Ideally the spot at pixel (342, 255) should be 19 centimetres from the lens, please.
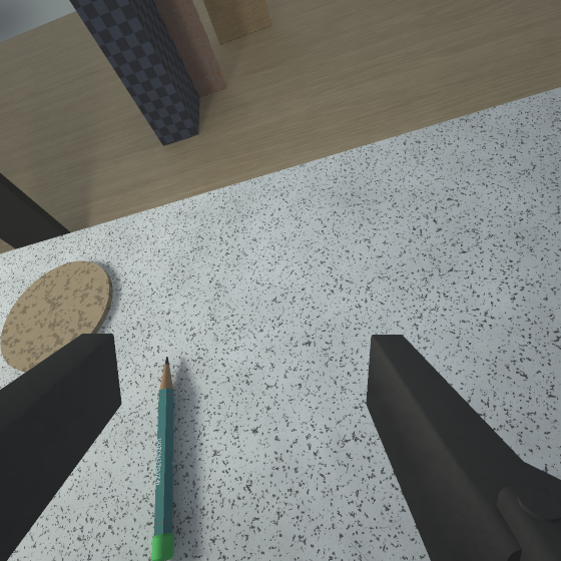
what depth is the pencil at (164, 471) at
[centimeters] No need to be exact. about 17 centimetres
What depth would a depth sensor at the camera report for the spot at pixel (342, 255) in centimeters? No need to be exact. about 22 centimetres
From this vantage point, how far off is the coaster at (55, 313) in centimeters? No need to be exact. about 25 centimetres
